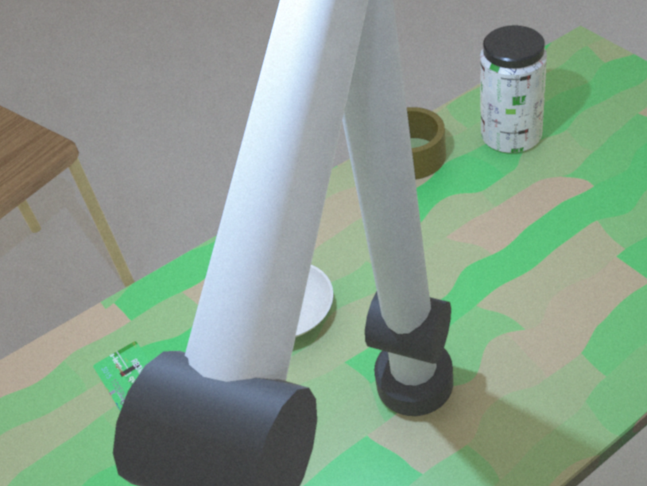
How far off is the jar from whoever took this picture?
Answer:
107.4cm
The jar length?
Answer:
16.4cm
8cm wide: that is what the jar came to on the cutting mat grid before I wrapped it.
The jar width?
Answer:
8cm
